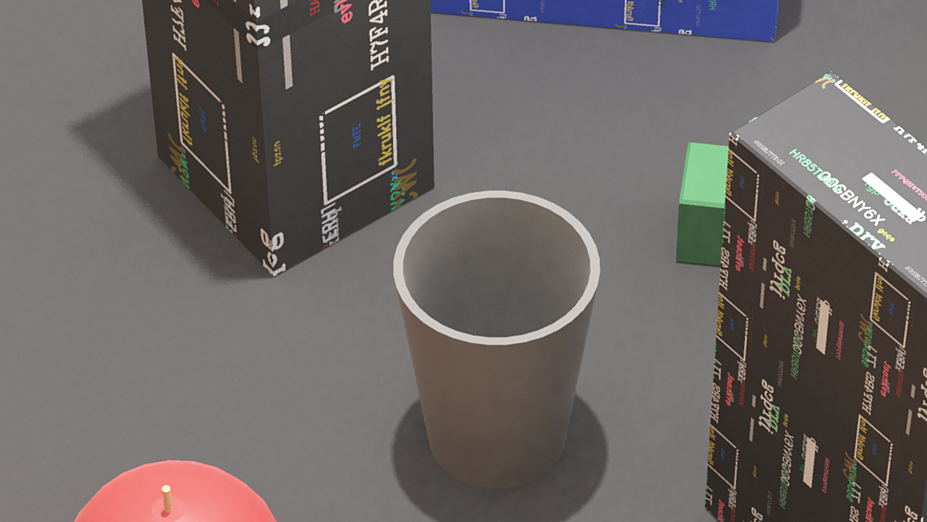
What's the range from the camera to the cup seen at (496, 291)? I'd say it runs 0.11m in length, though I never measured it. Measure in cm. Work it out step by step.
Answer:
Physical size ≈ 9.9 cm
Edges: (480, 191), (540, 476)
Apparent size = √((540 − 480)² + (476 − 191)²) = 291 px
Focal length ≈ 3660 px
Depth = focal length × physical size / apparent size = 3660 × 9.9 / 291 = 124.5 cm
